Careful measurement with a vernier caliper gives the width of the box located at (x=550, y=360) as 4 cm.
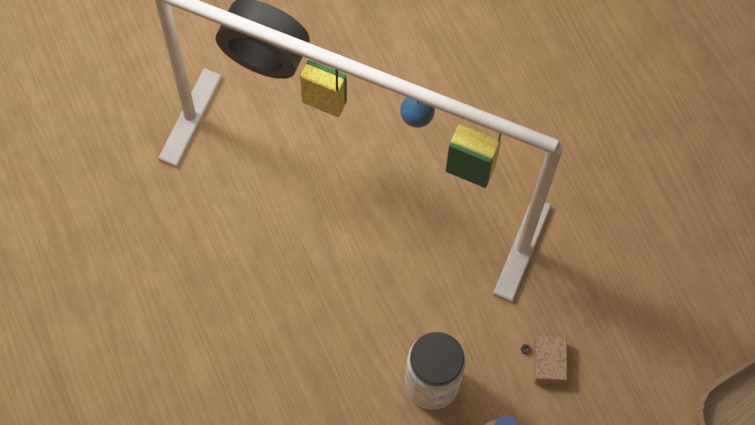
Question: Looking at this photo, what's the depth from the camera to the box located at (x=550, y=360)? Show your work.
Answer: True size = 4.0 cm (your figure)
Edge pixels: (534, 360), (566, 360)
Apparent size = 566 − 534 = 32 px
Focal length ≈ 1530 px
Depth = focal length × true size / apparent size = 1530 × 4.0 / 32 = 191.2 cm
